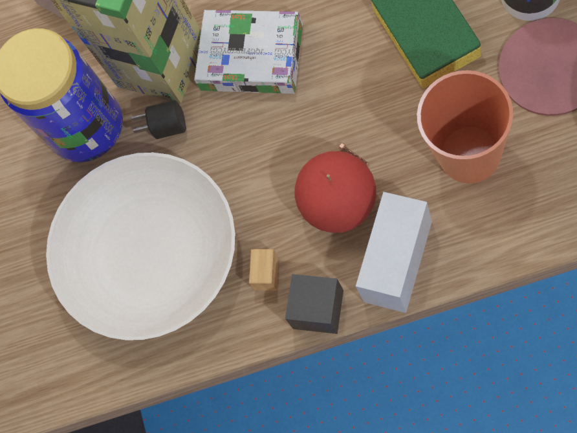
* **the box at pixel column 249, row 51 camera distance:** 1189 millimeters
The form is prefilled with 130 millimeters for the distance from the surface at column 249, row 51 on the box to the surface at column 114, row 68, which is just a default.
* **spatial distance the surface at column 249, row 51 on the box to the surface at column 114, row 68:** 125 millimeters
